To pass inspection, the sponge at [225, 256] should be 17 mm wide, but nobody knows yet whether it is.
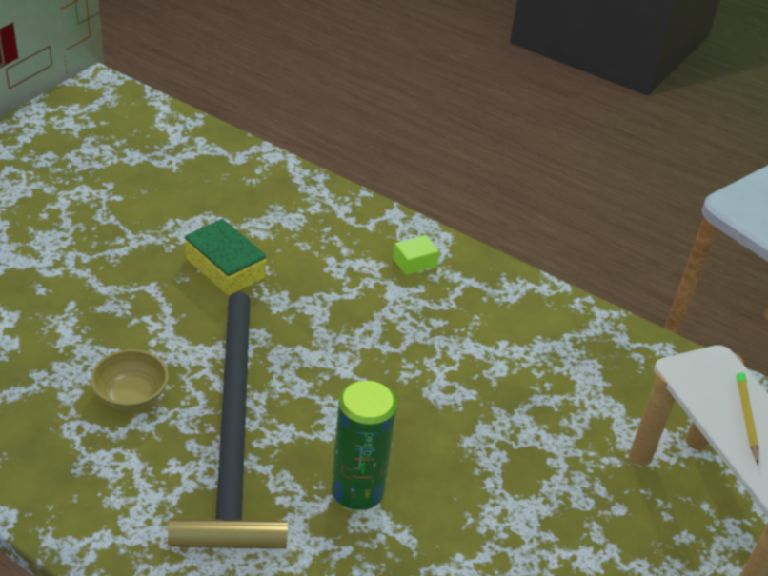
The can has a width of 51 mm.
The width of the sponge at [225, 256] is 64 mm.
